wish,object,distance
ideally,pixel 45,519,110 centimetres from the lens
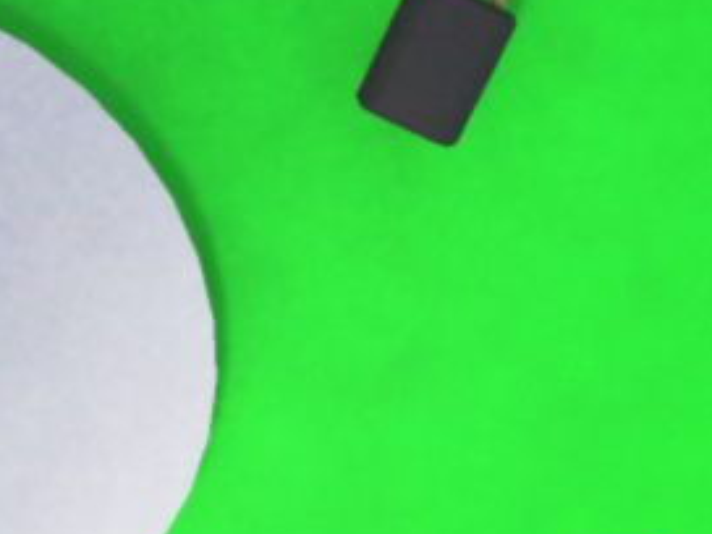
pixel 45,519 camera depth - 41.9 centimetres
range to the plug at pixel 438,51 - 36.5 centimetres
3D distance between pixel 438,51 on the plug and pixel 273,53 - 5.5 centimetres
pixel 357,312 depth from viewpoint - 41.1 centimetres
